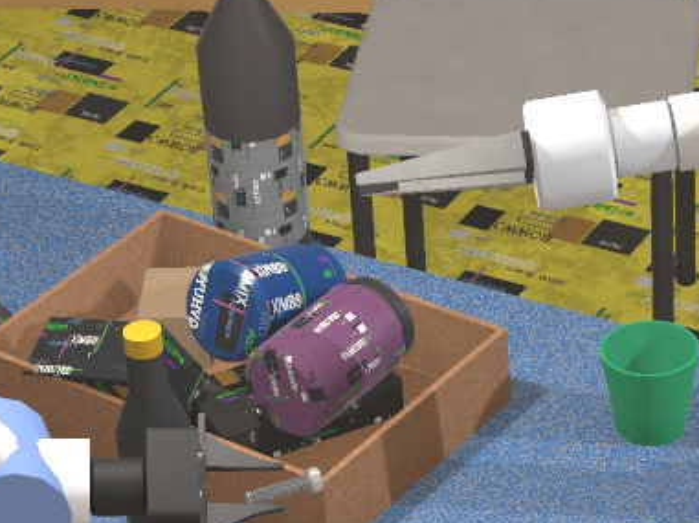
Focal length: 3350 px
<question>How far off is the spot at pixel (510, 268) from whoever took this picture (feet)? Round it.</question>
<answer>16</answer>
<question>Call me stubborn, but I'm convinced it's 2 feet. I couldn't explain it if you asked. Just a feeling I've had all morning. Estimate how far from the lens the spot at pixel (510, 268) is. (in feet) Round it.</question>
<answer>16</answer>
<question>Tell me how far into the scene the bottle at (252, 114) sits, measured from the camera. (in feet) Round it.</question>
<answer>10</answer>
